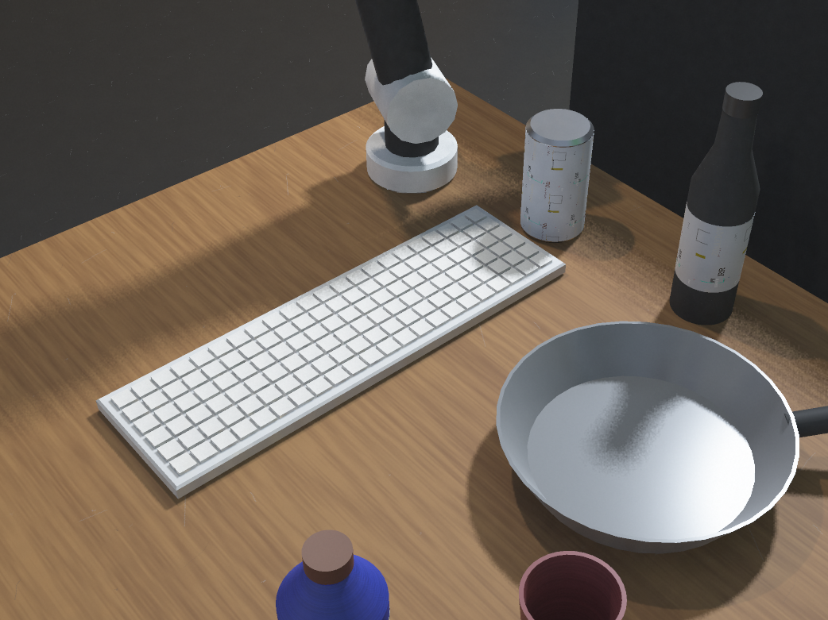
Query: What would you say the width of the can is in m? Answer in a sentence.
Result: My estimate is 0.064 m.
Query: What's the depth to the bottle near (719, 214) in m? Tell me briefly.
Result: Around 0.967 m.
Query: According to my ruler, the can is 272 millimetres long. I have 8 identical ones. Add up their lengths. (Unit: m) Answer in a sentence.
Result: It works out to 2.176 m.
